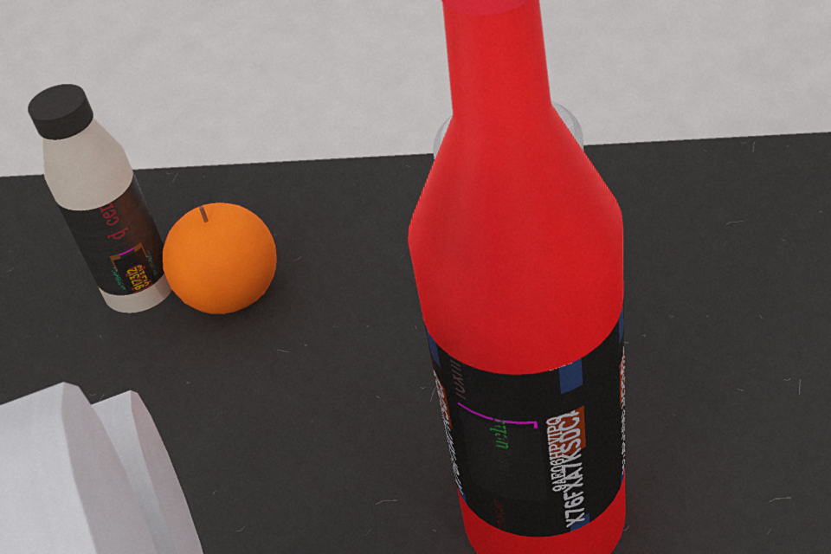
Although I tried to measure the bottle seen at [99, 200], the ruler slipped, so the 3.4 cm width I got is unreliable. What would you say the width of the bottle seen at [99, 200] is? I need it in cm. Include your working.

Depth ≈ 61.4 cm
Edge pixels: (62, 215), (136, 180)
Apparent size = sqrt((136 - 62)^2 + (215 - 180)^2) = 82 px
Focal length ≈ 1130 px
Real size = depth * apparent size / focal length = 61.4 * 82 / 1130 = 4.5 cm
